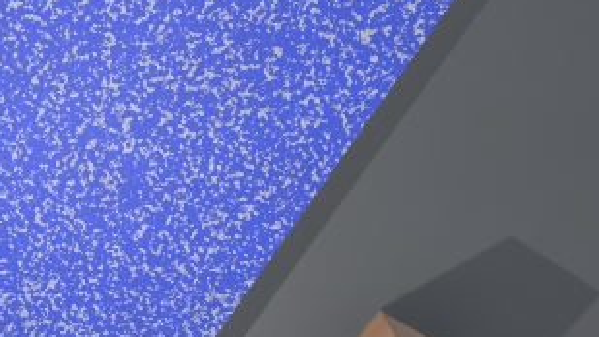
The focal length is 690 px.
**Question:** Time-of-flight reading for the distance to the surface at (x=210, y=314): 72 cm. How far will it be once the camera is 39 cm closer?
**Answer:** 33 cm

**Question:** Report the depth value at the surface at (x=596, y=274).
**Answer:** 19.7 cm

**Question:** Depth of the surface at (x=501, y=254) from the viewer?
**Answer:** 19.1 cm

